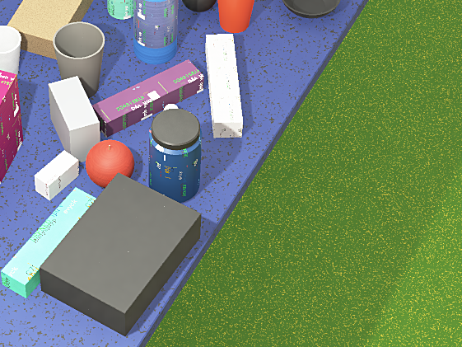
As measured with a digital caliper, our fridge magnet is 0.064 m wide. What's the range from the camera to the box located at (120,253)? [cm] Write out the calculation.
Real span ≈ 22.5 cm
Edge pixels: (76, 309), (163, 194)
Span in the image = √((163 − 76)² + (309 − 194)²) = 144 px
Focal length ≈ 1420 px
Depth = focal length × real span ÷ span in the image = 1420 × 22.5 ÷ 144 = 221.9 cm
